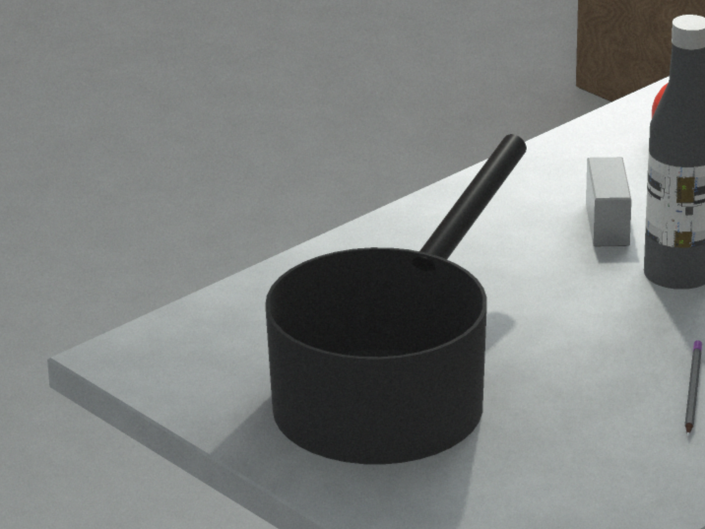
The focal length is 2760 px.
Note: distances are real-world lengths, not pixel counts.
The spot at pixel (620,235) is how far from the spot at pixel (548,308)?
0.12 m or so.
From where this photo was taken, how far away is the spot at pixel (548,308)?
I'd estimate 2.29 m.
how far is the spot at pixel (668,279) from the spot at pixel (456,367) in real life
They're about 0.31 m apart.
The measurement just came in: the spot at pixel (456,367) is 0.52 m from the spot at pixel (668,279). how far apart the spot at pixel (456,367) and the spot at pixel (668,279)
0.52 m, going by the figure you gave.
